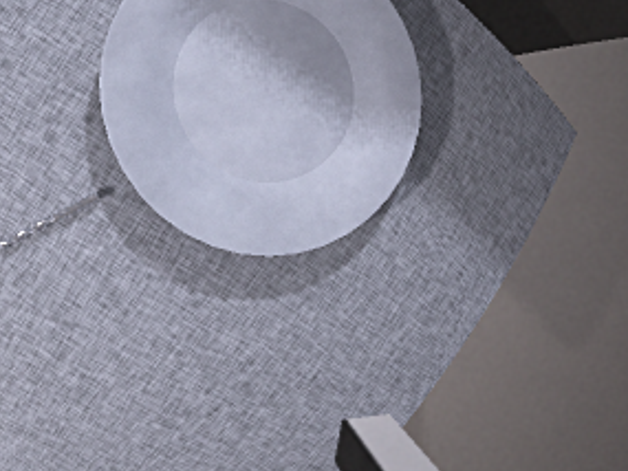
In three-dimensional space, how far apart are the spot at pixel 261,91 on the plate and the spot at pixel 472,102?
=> 20.3 centimeters.
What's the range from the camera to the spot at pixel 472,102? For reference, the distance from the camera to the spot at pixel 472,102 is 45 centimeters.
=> 45 centimeters.
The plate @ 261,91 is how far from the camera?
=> 37.6 centimeters.
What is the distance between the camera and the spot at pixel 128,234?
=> 36.4 centimeters.
